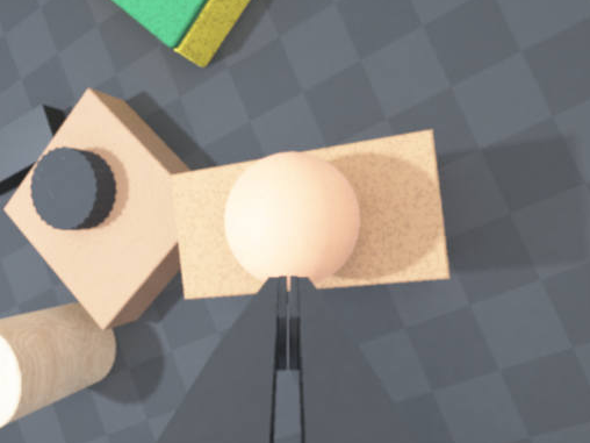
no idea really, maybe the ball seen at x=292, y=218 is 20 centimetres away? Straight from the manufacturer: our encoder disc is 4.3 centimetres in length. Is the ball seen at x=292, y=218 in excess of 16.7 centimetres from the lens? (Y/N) N
